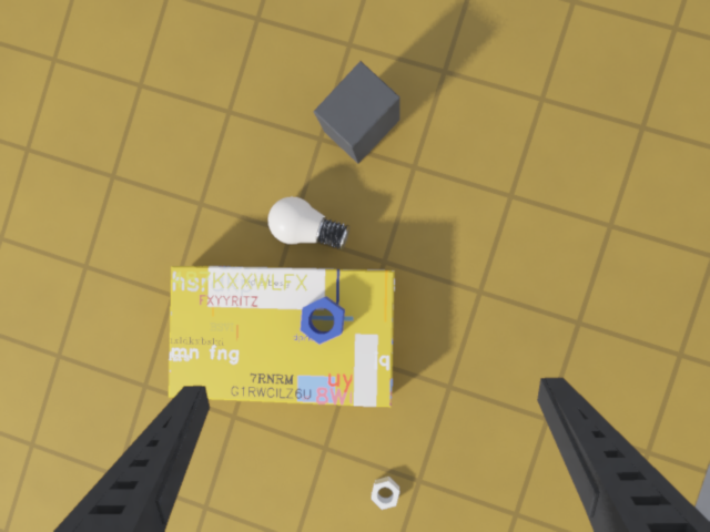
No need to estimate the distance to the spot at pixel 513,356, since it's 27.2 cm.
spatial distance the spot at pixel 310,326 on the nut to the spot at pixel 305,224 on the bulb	5.1 cm
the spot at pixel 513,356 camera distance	27.2 cm
